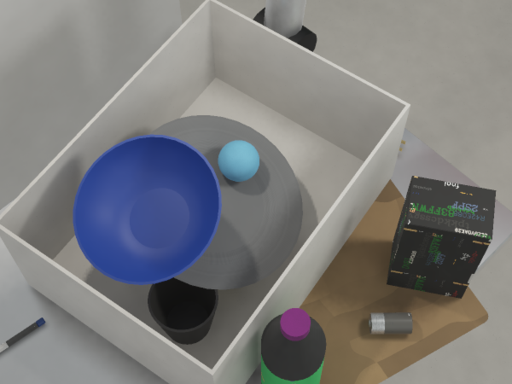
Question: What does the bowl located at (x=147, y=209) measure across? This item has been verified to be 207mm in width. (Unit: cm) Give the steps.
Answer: Physical span ≈ 20.7 cm, as given
There's nothing to calculate: the width is 20.7 cm.
